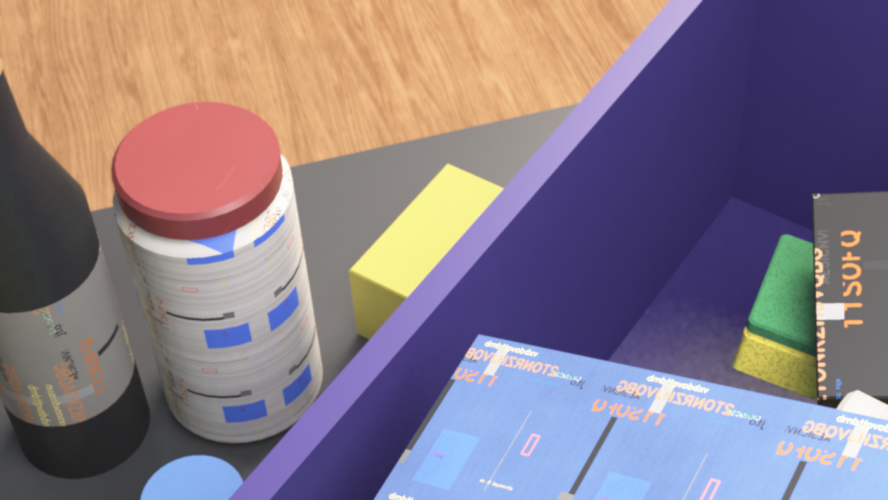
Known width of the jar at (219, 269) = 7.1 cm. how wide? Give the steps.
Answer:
Actual size ≈ 7.1 cm (from the question)
Answer: 7.1 cm
